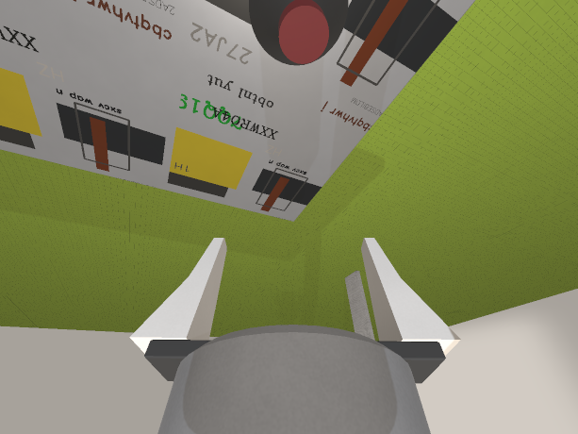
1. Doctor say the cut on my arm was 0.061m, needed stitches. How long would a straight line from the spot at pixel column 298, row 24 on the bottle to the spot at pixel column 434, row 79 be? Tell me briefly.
Somewhere around 1.118m.
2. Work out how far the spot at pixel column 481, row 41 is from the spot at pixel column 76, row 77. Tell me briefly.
1.2m or so.
